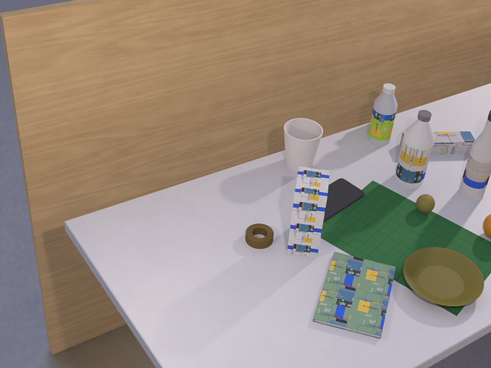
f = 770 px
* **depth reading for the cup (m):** 1.8
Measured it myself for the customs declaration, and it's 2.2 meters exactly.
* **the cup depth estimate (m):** 2.2
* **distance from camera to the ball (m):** 2.2
